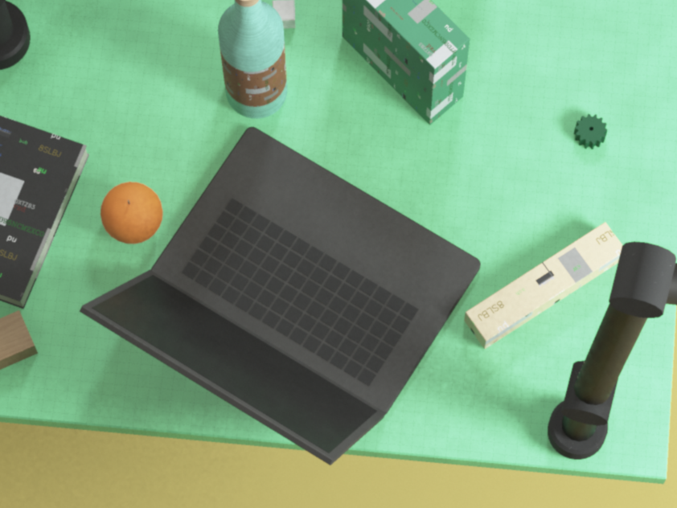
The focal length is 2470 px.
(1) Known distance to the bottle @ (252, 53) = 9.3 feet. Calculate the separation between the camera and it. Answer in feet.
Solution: 9.3 feet
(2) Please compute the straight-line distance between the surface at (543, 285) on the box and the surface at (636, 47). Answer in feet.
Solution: 1.1 feet
